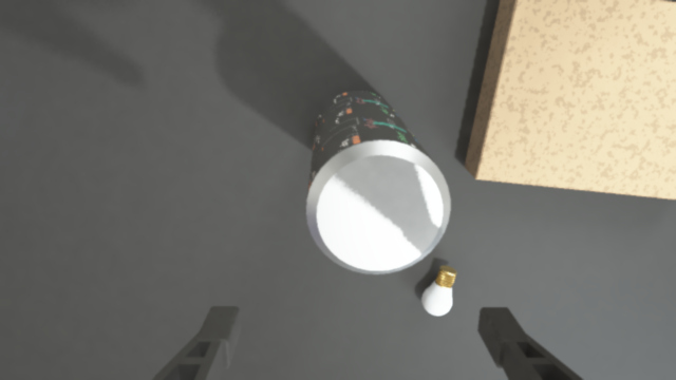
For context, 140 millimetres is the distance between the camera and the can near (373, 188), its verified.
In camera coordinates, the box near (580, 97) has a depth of 226 millimetres.
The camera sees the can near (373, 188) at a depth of 140 millimetres.
